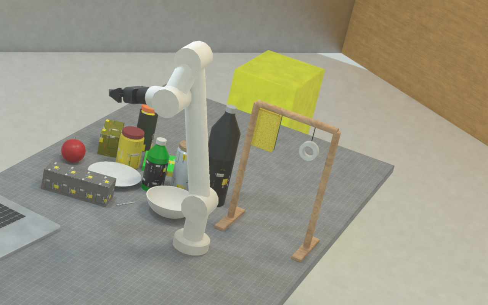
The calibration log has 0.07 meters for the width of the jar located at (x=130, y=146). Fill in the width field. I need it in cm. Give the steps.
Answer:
True size ~ 7.0 cm (from the question)
No estimate is needed, so the answer is 7.0 cm.
